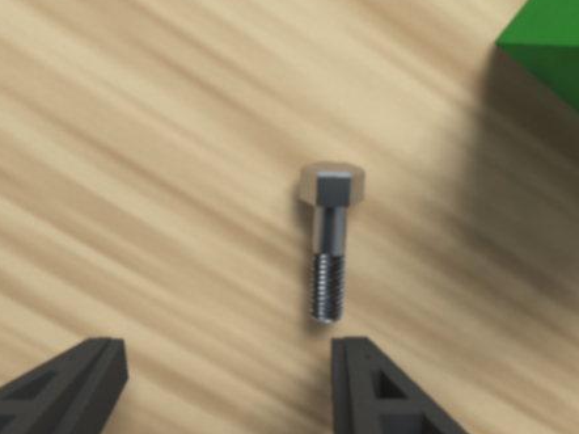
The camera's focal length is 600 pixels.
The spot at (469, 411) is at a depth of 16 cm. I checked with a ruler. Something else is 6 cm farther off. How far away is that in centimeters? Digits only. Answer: 22
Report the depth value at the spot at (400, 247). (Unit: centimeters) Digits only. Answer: 15
